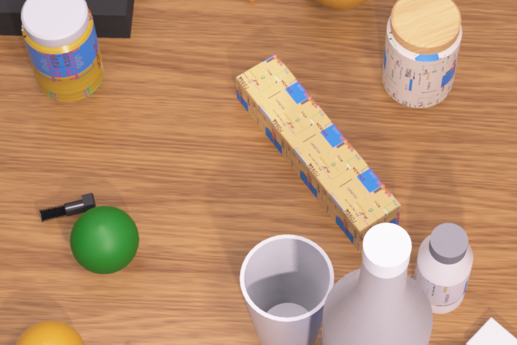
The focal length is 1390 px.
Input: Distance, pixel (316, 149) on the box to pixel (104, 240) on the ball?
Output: about 196 millimeters
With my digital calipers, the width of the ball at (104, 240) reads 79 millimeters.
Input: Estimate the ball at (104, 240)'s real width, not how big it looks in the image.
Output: 79 millimeters
